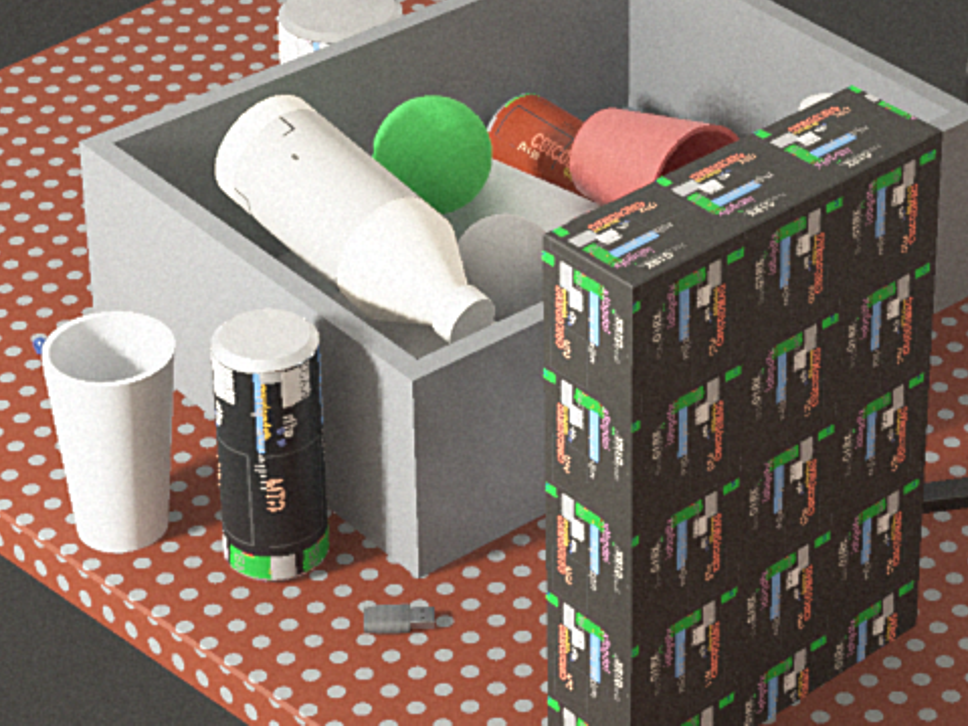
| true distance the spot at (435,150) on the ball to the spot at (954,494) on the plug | 34 cm. |
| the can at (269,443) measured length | 14 cm. |
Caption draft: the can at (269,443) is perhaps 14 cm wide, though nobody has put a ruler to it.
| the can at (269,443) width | 5 cm. |
